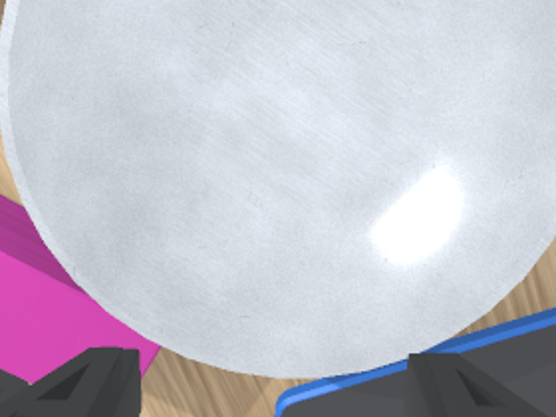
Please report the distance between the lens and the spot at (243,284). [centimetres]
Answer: ~20.8 cm
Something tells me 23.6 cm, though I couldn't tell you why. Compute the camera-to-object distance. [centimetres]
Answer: ~20.8 cm
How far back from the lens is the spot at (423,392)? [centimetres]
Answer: ~8.8 cm
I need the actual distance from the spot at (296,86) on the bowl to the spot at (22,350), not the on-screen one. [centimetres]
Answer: ~11.6 cm
